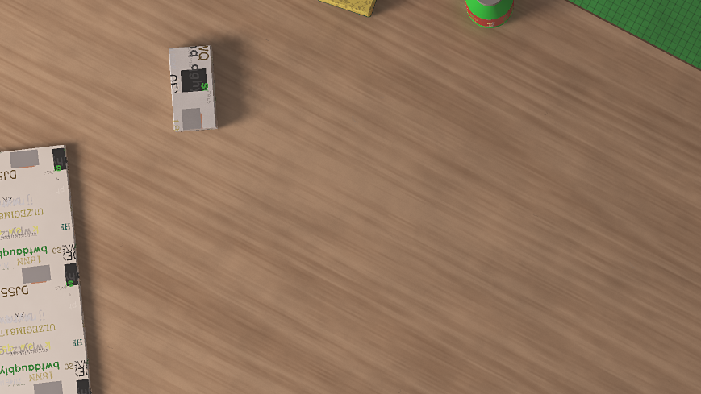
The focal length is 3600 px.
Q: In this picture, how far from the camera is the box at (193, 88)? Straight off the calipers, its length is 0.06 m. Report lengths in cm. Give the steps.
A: Actual size = 6.0 cm (given)
Opposite edges: (190, 47), (195, 130)
Size in the image = √((195 − 190)² + (130 − 47)²) = 83 px
Depth = focal length × actual size / size in the image = 3600 × 6.0 / 83 = 260.2 cm
